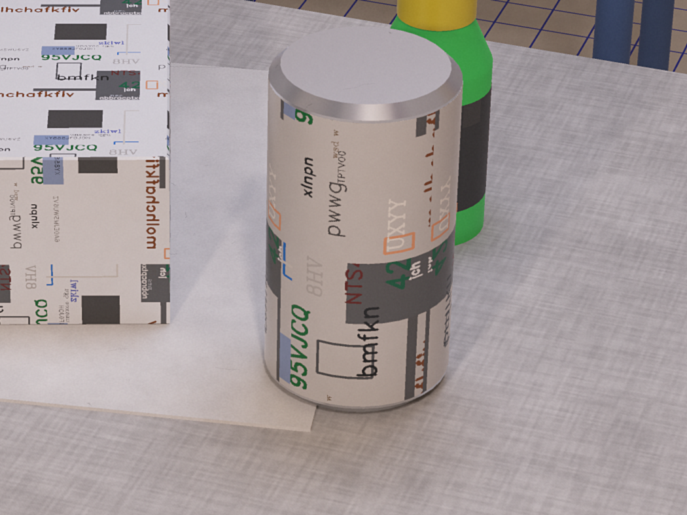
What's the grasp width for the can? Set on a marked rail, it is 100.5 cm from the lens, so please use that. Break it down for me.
Depth = 100.5 cm, as given
Edge pixels: (266, 215), (455, 222)
Span in the image = √((455 - 266)² + (222 - 215)²) = 189 px
Focal length ≈ 2920 px
True span = depth × span in the image / focal length = 100.5 × 189 / 2920 = 6.5 cm
